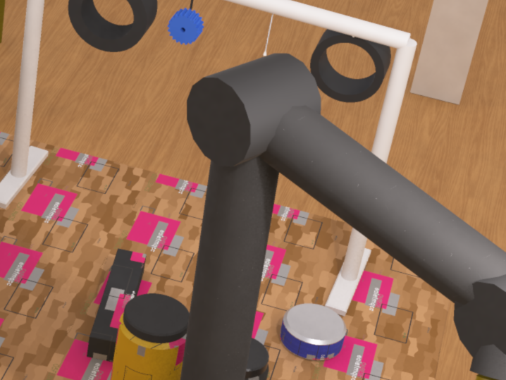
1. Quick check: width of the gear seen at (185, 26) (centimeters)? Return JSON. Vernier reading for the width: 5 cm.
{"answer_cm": 5}
